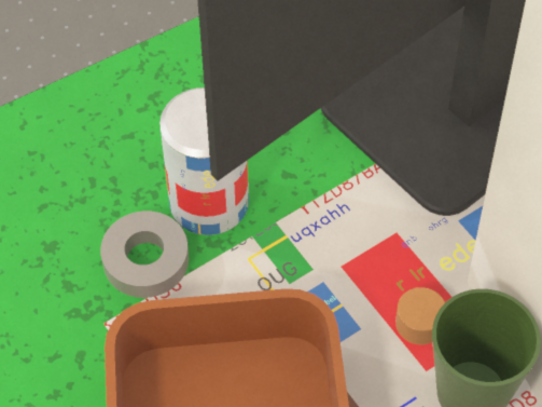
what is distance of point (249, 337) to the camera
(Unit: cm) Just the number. 113.6
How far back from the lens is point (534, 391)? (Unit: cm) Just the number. 111.4
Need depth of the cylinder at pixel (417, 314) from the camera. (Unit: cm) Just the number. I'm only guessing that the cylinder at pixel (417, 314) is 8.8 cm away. 112.7
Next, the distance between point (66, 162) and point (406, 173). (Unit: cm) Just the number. 29
